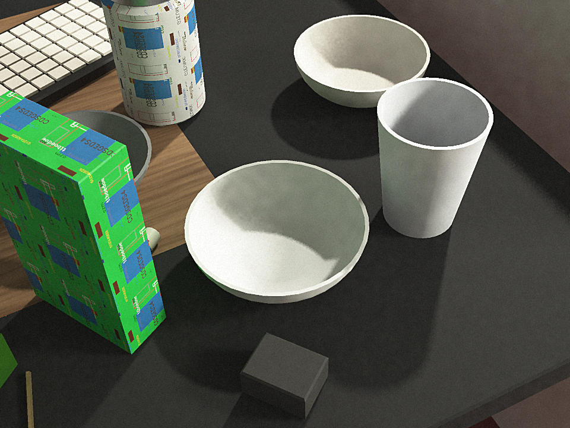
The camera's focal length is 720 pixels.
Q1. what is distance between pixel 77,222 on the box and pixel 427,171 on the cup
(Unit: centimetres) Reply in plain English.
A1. Around 24.3cm.

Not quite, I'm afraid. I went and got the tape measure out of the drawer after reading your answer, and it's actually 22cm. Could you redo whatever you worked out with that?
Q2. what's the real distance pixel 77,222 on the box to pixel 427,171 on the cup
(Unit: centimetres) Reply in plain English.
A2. It's 22cm.

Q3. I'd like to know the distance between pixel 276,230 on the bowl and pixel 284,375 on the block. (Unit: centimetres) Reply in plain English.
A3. 13.2cm

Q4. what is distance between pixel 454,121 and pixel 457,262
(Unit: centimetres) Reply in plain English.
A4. I get 9.9cm.

